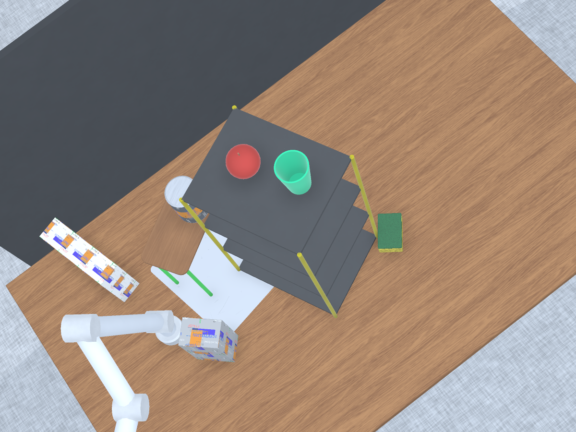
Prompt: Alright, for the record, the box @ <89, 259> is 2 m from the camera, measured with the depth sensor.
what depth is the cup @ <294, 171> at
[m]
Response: 1.65 m

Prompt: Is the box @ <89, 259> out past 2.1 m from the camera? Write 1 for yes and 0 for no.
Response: 0

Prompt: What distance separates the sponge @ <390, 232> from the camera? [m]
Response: 2.02 m

